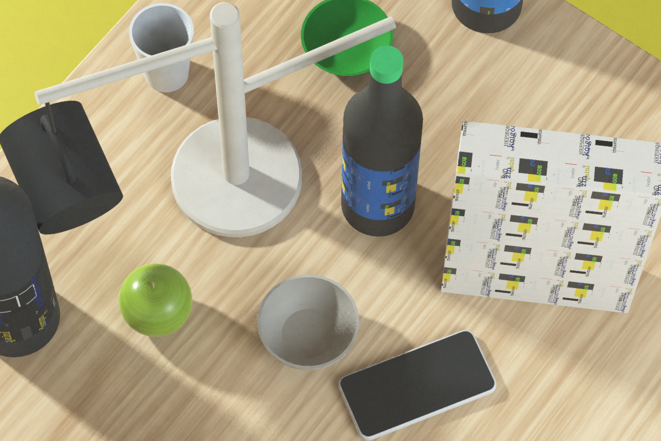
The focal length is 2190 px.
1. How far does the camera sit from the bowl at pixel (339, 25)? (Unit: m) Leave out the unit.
2.34
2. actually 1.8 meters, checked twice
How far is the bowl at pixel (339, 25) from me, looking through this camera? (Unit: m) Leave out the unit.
1.8
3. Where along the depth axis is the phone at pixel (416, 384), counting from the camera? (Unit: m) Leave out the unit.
1.66
